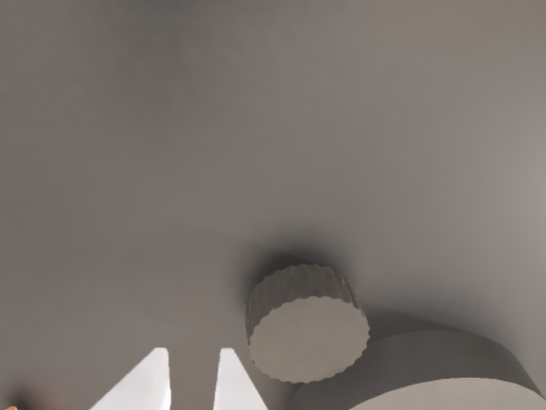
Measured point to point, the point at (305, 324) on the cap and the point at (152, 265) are 5 cm apart.
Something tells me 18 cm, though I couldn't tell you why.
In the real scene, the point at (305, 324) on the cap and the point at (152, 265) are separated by 5 cm, point to point.
